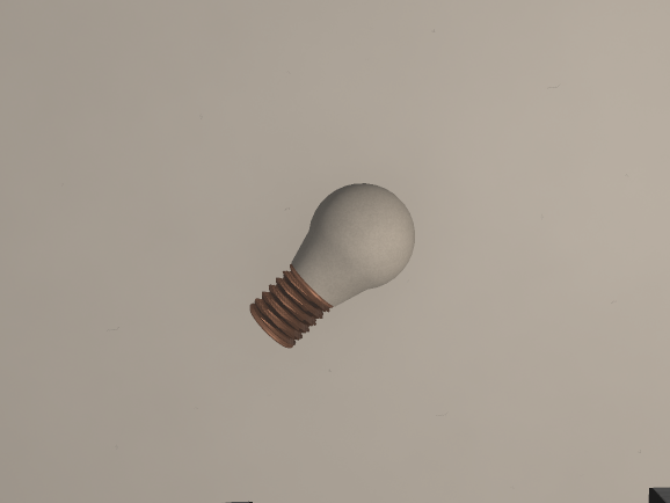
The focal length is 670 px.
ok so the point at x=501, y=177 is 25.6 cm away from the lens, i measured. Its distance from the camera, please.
25.6 cm
